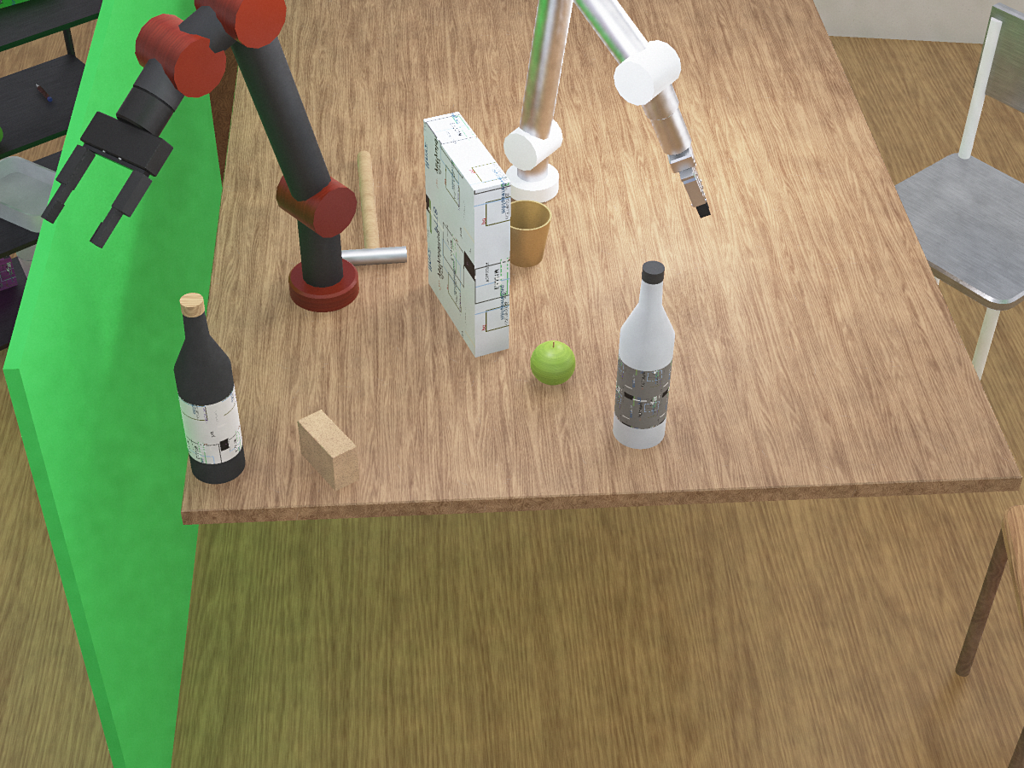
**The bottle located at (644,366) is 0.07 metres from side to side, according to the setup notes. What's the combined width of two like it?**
0.14 metres.

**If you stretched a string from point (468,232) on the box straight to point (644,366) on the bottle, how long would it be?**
0.32 metres.

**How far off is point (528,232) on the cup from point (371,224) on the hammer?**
0.27 metres.

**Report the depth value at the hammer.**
2.45 metres.

